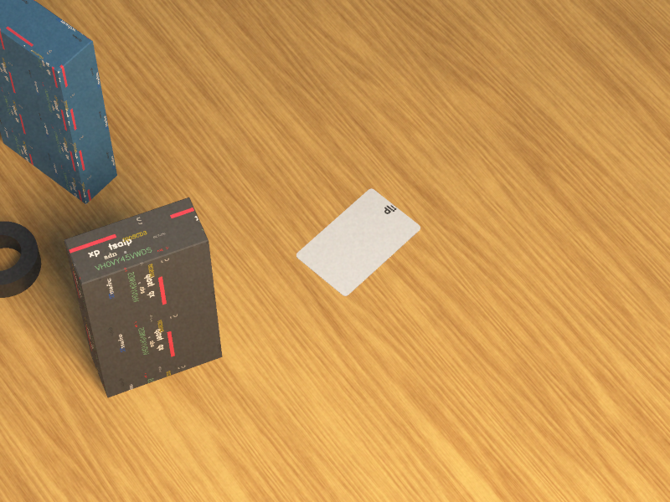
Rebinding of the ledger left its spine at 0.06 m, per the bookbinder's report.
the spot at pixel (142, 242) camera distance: 1.31 m
